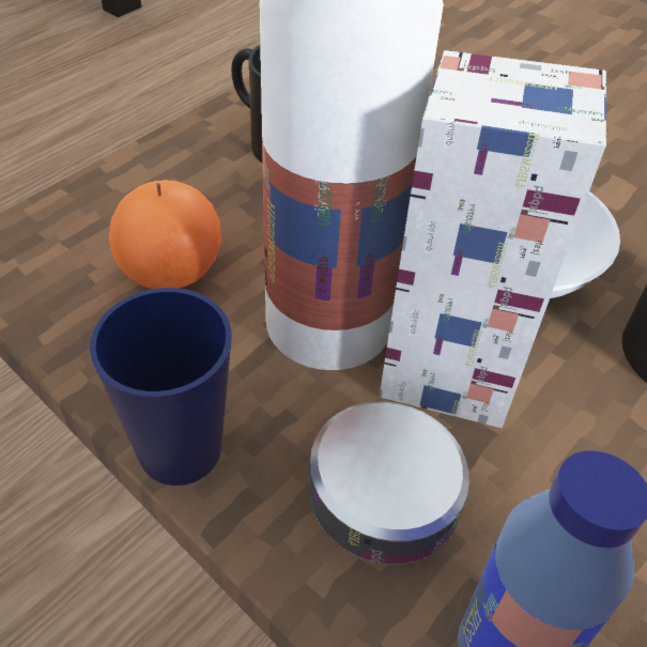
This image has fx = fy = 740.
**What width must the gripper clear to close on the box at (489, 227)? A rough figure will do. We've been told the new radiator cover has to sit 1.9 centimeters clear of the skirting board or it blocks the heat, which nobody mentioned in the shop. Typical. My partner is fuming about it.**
8 centimeters.

